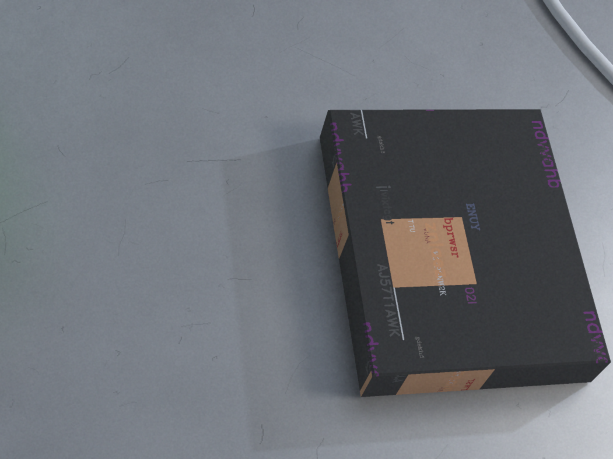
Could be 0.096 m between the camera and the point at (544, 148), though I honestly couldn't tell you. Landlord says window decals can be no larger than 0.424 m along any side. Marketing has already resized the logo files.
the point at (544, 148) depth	0.469 m
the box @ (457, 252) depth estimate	0.436 m
